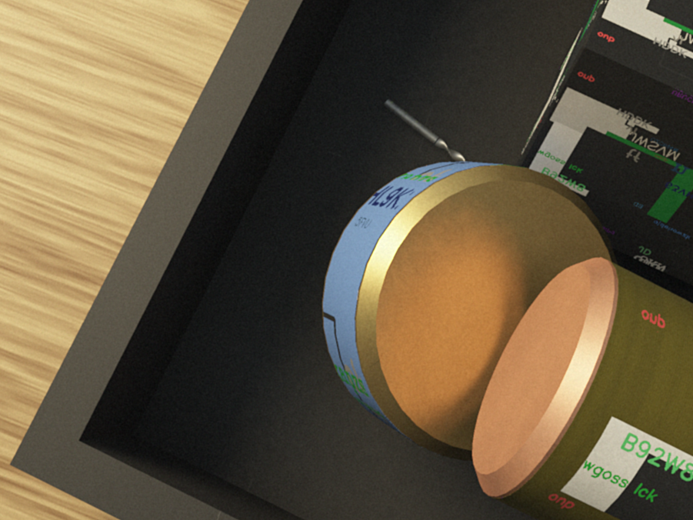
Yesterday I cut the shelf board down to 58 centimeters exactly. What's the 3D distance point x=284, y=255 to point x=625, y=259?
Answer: The straight-line distance between point x=284, y=255 and point x=625, y=259 is 11.8 centimeters.
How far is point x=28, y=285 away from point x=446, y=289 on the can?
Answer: Taking depth into account, point x=446, y=289 on the can and point x=28, y=285 are 16 centimeters apart.
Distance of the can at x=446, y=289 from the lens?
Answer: The z-distance from the camera to the can at x=446, y=289 is 29.2 centimeters.
